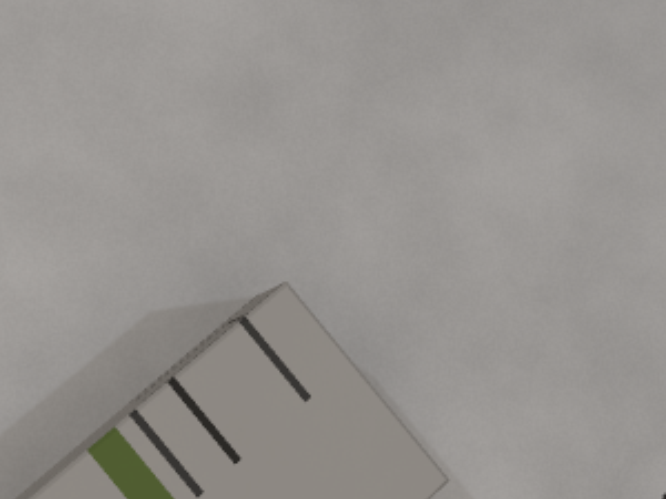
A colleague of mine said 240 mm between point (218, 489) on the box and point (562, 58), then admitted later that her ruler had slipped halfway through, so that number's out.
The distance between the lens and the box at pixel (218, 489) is 212 mm.
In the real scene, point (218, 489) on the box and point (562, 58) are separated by 142 mm, point to point.
